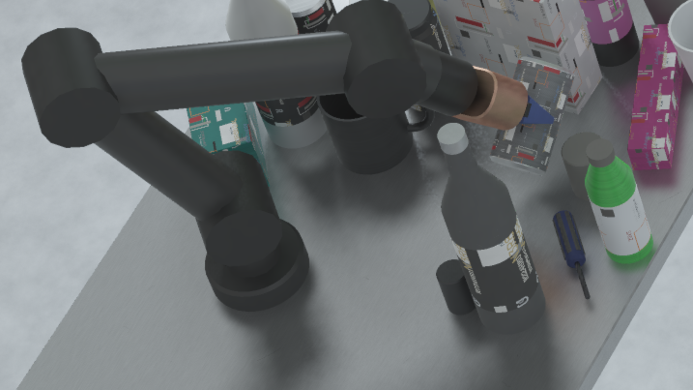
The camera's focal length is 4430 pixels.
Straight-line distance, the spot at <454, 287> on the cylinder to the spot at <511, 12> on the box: 0.33m.
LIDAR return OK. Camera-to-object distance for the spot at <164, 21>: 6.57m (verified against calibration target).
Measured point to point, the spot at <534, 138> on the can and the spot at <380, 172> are 0.23m apart.
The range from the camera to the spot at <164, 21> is 6.57m.
